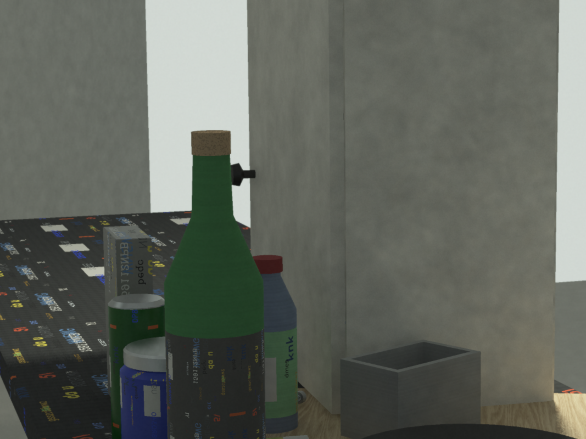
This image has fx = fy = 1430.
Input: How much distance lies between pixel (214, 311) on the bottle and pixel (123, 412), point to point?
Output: Approx. 8.2 inches.
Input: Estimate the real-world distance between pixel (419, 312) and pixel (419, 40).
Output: Approx. 10.4 inches.
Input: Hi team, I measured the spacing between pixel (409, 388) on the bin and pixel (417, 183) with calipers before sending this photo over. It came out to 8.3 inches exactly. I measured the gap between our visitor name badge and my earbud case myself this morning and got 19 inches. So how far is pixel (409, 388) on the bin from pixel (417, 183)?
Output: 8.3 inches.
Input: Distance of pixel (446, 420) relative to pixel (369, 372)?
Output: Approx. 3.5 inches.
